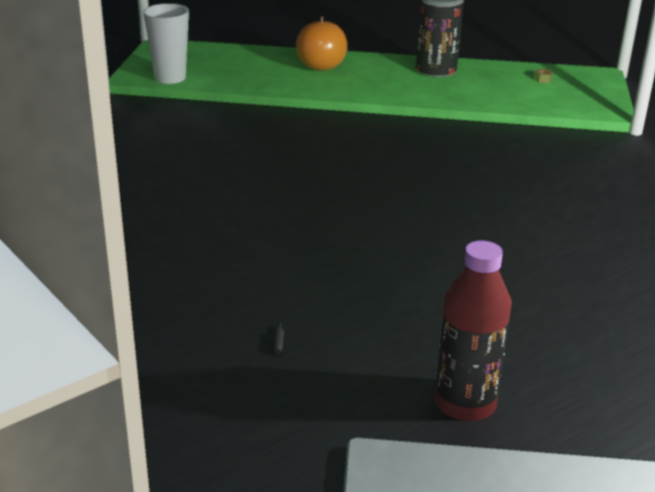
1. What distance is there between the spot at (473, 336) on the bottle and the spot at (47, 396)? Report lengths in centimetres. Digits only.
60.2
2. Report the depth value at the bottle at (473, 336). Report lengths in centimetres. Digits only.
85.1
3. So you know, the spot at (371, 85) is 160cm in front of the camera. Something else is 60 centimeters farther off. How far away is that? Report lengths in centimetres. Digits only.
220
